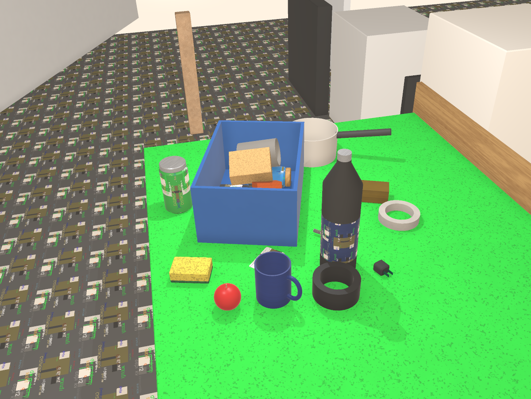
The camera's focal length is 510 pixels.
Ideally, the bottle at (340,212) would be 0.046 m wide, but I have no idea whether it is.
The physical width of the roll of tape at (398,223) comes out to 0.108 m.
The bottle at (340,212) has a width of 0.085 m.
